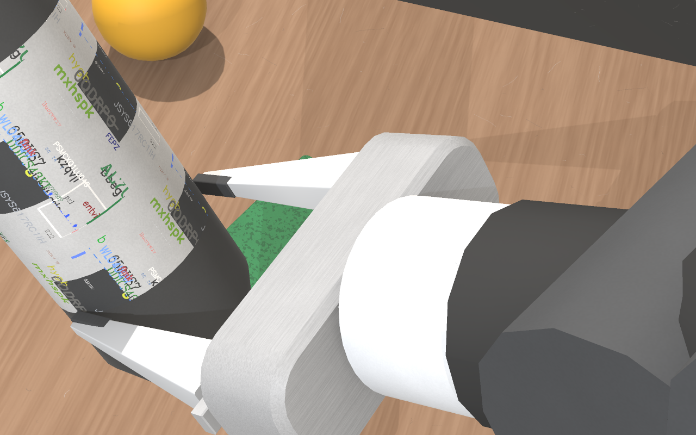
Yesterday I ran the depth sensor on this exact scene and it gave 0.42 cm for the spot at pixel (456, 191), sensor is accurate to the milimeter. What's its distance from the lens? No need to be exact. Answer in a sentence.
I think there's been a mix-up: it looks like 0.42 metres, not 0.42 cm.
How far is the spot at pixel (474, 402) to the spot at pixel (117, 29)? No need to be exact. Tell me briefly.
Approximately 0.53 metres.
